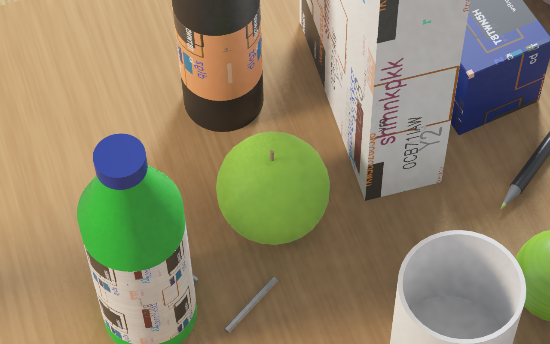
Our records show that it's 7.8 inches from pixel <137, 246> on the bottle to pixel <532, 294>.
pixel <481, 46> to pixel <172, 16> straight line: 7.4 inches
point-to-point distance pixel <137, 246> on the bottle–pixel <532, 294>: 7.8 inches
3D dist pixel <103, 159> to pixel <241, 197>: 4.8 inches
